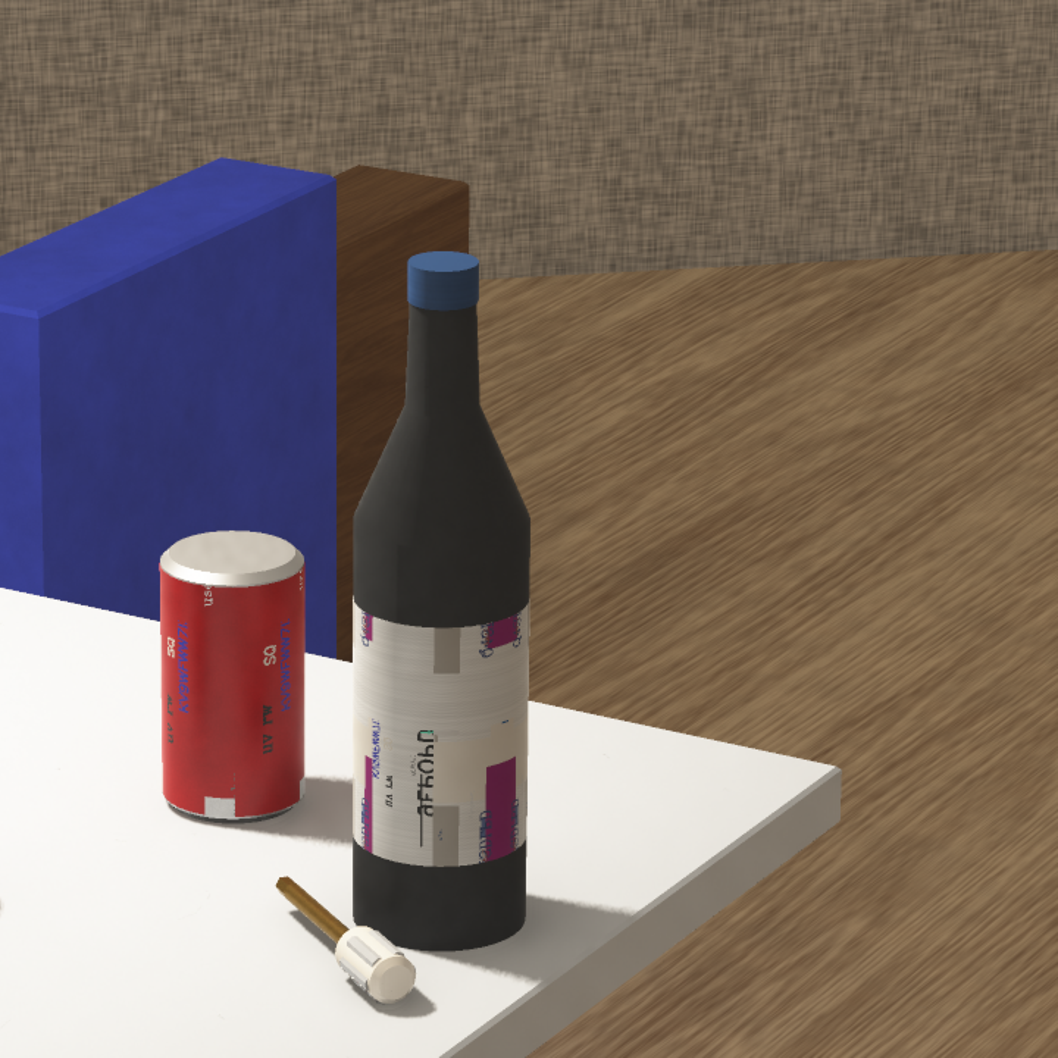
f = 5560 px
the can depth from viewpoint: 252 cm
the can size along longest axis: 13 cm
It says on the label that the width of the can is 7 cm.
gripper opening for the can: 7 cm
